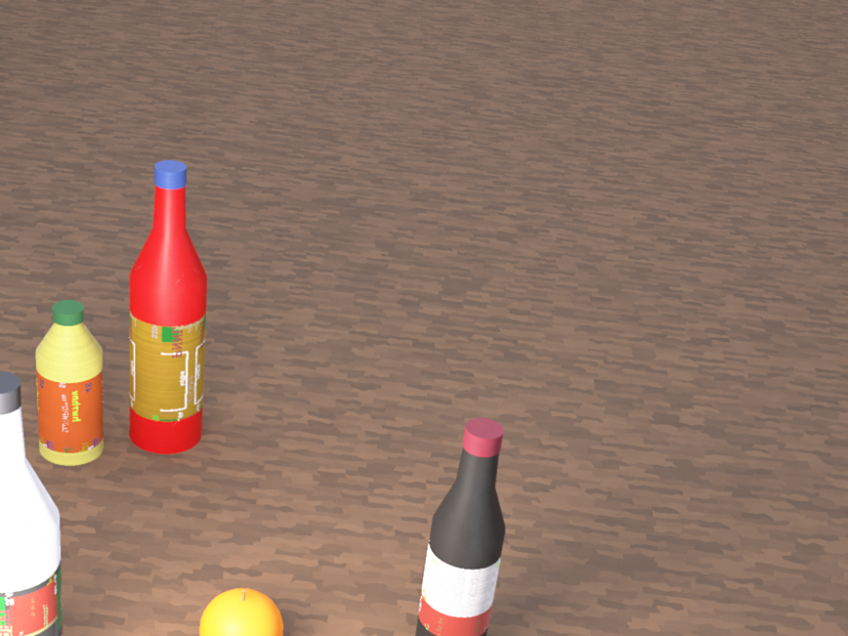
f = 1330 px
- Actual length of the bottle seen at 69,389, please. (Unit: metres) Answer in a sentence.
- The longest visible dimension of the bottle seen at 69,389 is 0.17 metres.
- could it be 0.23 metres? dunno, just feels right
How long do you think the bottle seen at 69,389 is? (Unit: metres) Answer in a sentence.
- The true length of the bottle seen at 69,389, not its pixel size, is 0.17 metres.
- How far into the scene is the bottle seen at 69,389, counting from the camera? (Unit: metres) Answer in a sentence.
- Seen from the camera, the bottle seen at 69,389 lies at a depth of 1.3 metres.
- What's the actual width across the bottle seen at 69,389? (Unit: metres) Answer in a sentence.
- The width across the bottle seen at 69,389 works out to 0.06 metres.
